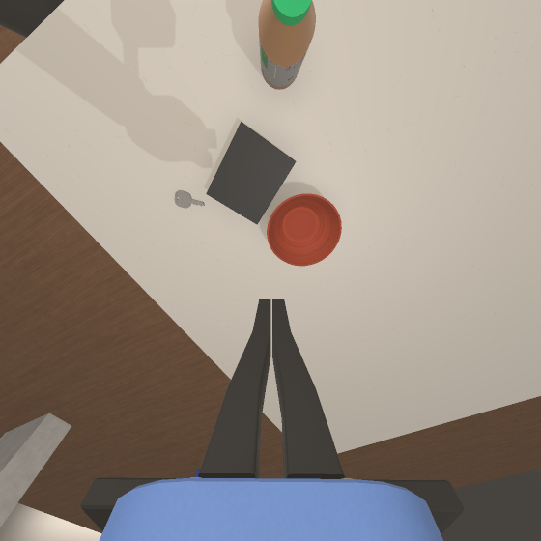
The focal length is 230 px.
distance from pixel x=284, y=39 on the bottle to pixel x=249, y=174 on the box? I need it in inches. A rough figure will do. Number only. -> 6
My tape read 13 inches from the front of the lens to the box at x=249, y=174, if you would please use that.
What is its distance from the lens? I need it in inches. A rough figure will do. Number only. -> 13
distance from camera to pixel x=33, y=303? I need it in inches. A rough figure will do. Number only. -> 56
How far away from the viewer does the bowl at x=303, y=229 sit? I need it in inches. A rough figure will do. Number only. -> 15
